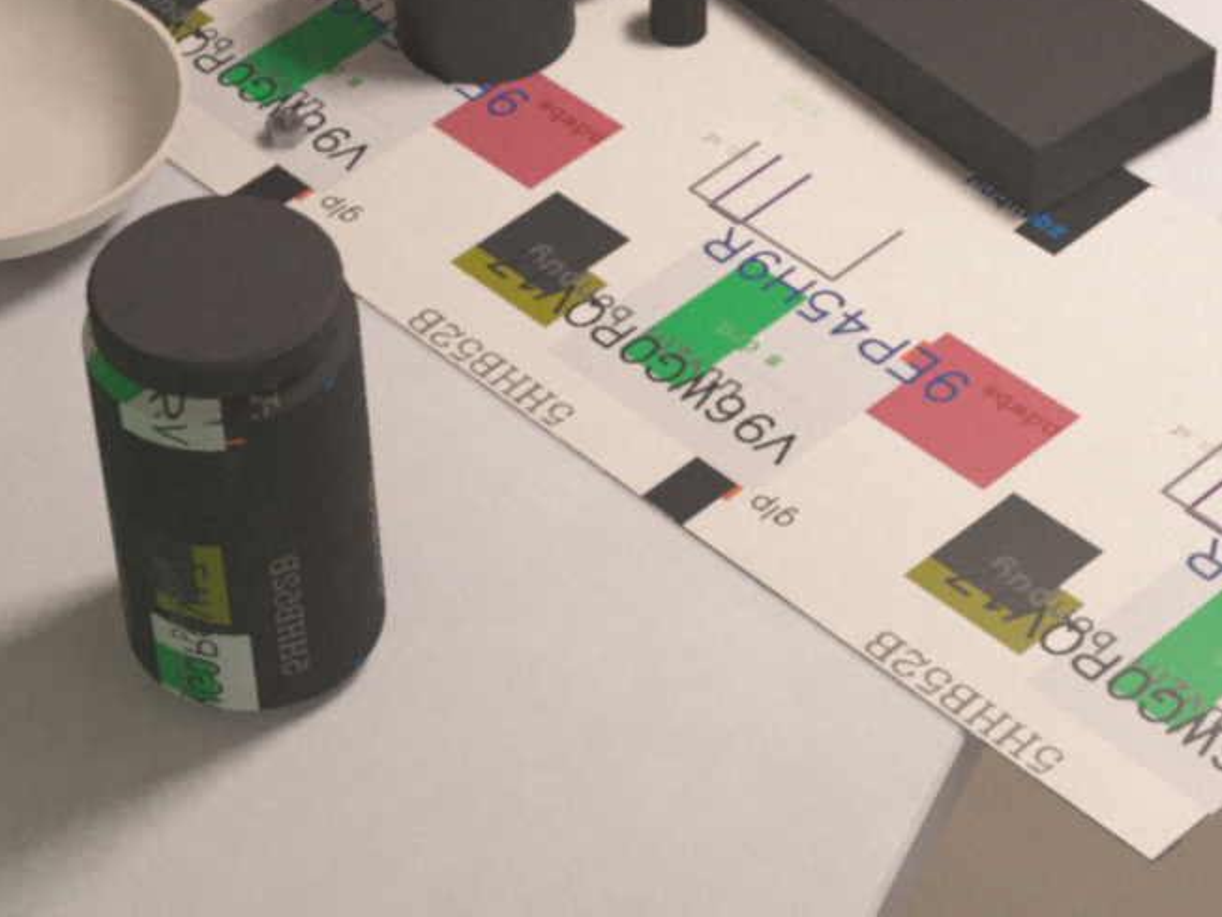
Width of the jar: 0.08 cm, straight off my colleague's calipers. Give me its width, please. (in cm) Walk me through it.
0.08 cm can't be right, so I'll go by the picture.
Distance from the camera ≈ 119.3 cm
Endpoints: (101, 473), (370, 432)
Size in pixels = √((370 - 101)² + (473 - 432)²) = 272 px
Focal length ≈ 4040 px
Real size = distance from the camera · size in pixels / focal length = 119.3 · 272 / 4040 = 8.0 cm
